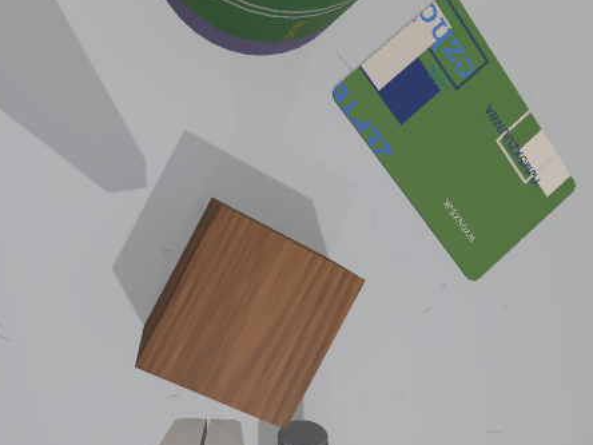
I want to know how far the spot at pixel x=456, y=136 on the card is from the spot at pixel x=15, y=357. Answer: My estimate is 15.9 centimeters.
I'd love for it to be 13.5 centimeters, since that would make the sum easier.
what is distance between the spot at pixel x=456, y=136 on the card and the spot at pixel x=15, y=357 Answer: That's roughly 15.9 centimeters.
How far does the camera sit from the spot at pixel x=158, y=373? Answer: I'd say 11 centimeters.
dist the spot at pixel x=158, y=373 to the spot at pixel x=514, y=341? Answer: About 13.3 centimeters apart.
